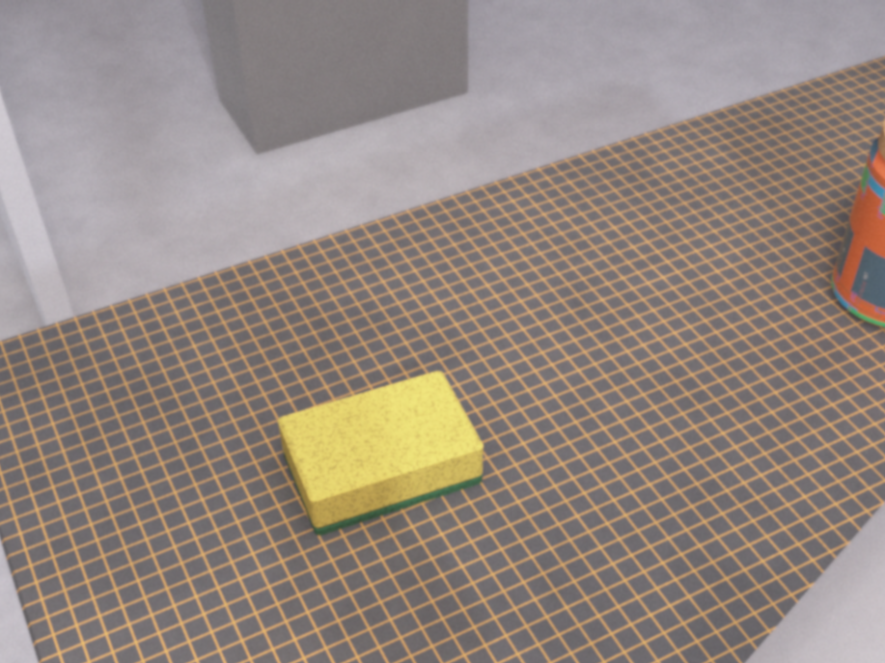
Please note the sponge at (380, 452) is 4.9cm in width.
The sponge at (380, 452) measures 4.9cm across.
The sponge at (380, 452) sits 44.6cm from the camera.
